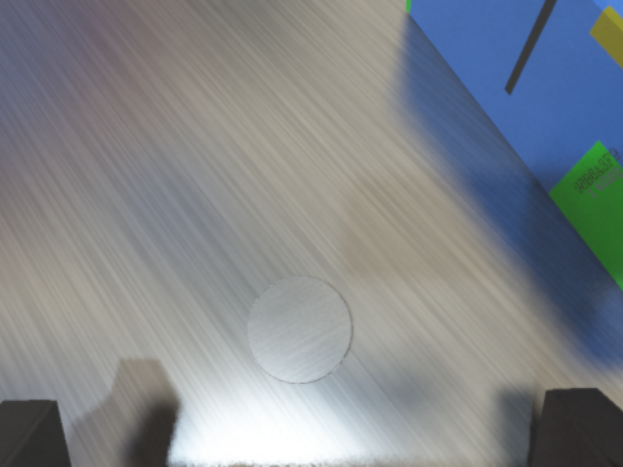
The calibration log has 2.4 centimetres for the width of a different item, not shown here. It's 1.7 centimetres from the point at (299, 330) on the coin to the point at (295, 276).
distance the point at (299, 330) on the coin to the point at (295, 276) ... 1.7 centimetres
